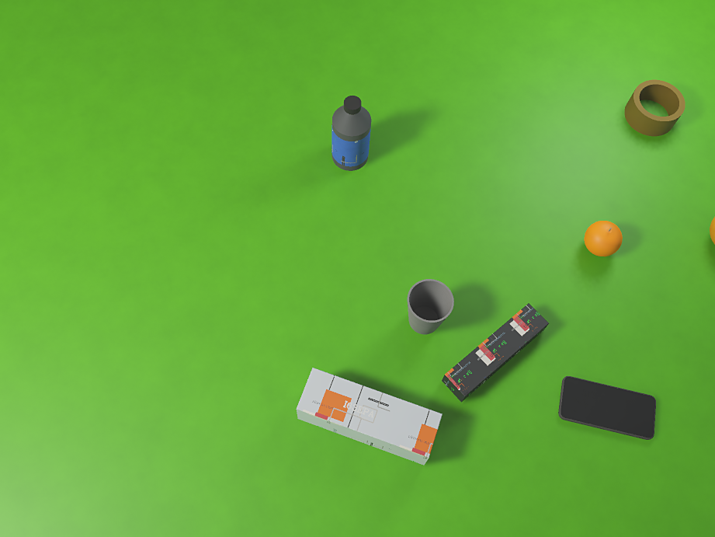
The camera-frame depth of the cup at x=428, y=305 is 125cm.
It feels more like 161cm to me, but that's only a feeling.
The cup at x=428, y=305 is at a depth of 125cm.
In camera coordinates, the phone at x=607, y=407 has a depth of 118cm.
